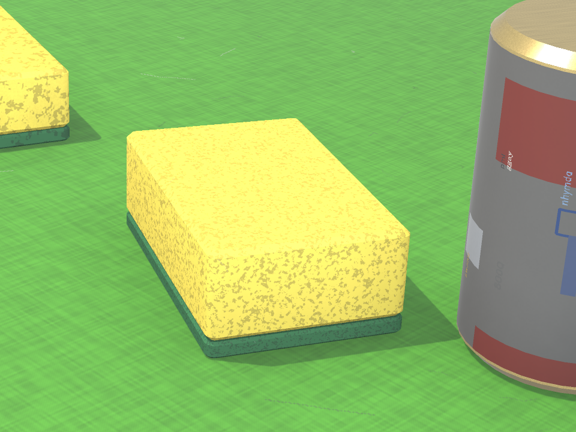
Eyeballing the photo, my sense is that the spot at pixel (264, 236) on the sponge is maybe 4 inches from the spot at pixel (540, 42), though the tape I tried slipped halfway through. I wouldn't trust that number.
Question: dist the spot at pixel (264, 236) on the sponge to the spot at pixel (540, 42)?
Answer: approx. 4.2 inches

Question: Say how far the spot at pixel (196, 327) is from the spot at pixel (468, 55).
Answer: approx. 13.3 inches

